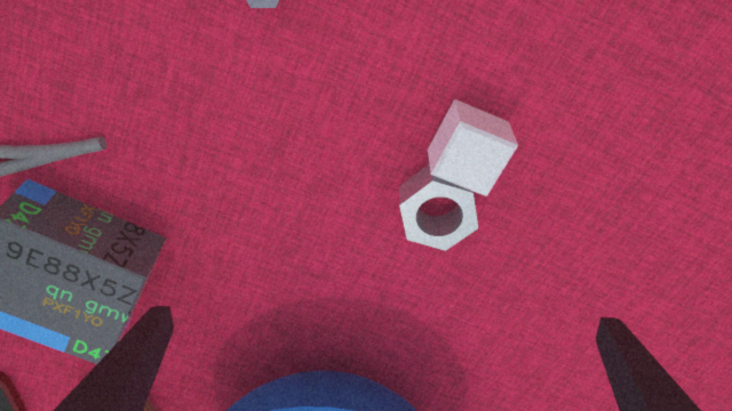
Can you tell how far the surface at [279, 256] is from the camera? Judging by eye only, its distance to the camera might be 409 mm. 312 mm
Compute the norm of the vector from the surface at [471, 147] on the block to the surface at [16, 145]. 200 mm
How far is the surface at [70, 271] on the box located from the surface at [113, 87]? 83 mm
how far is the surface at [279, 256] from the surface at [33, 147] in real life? 121 mm
